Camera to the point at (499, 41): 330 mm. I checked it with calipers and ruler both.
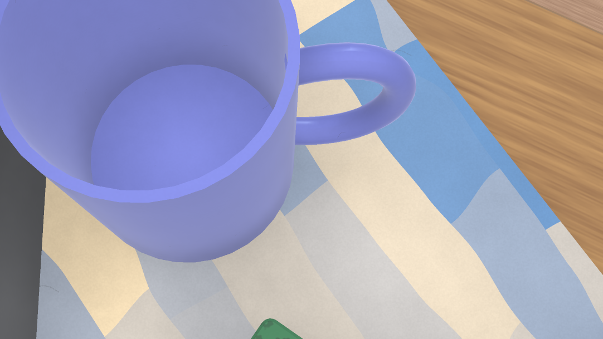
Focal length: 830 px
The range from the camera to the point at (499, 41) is 330 mm.
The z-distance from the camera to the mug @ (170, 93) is 316 mm.
